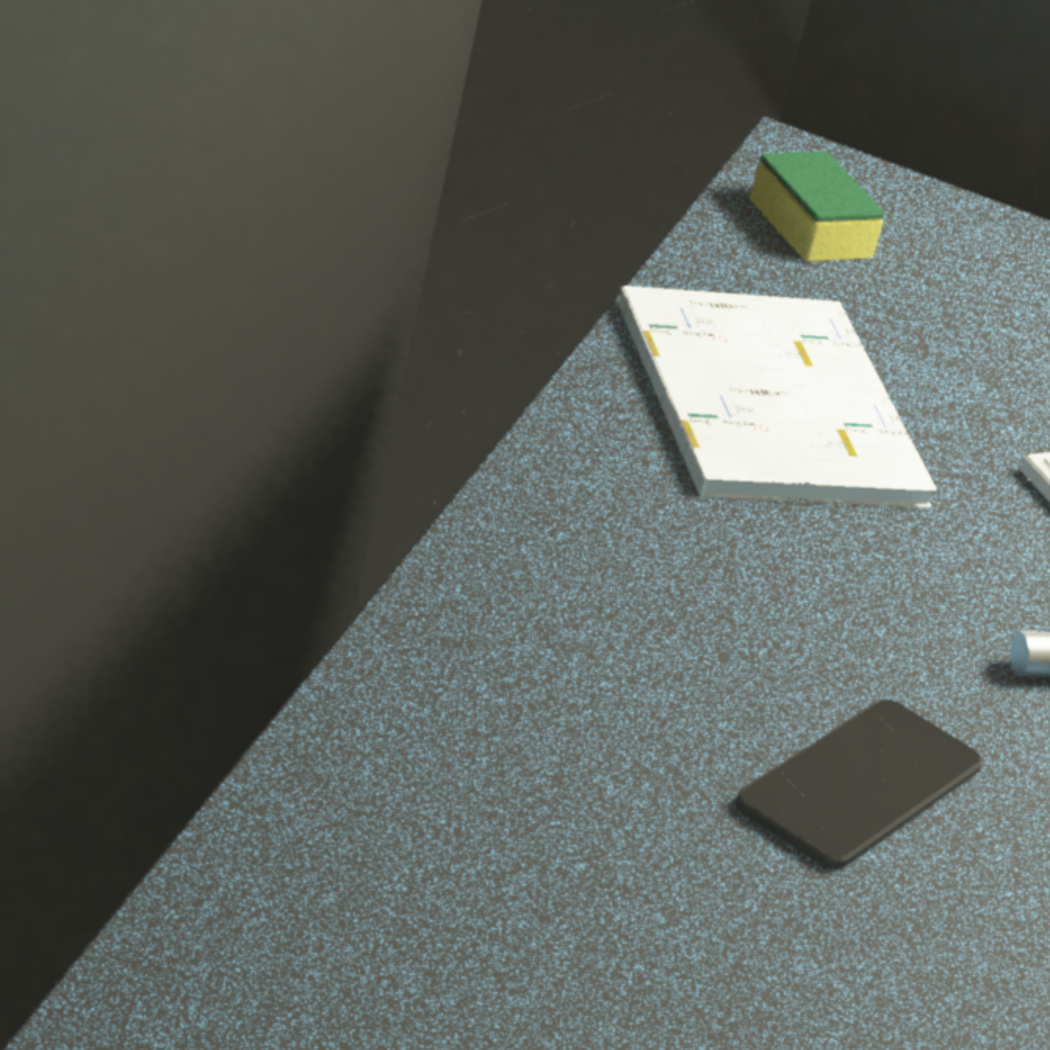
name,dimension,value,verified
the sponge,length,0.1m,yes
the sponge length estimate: 0.1m
